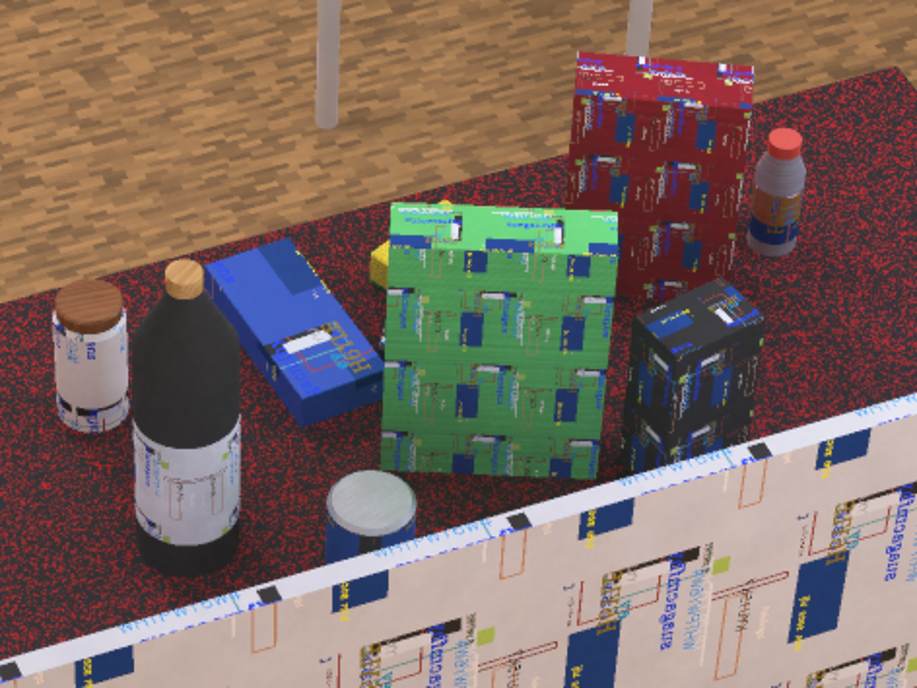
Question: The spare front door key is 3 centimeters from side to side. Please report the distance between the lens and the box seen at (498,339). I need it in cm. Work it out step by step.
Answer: Actual size ~ 18.7 cm
Endpoints: (385, 336), (608, 345)
Apparent size = sqrt((608 - 385)**2 + (345 - 336)**2) = 223 px
Focal length ~ 3730 px
Depth = focal length * actual size / apparent size = 3730 * 18.7 / 223 = 312.8 cm
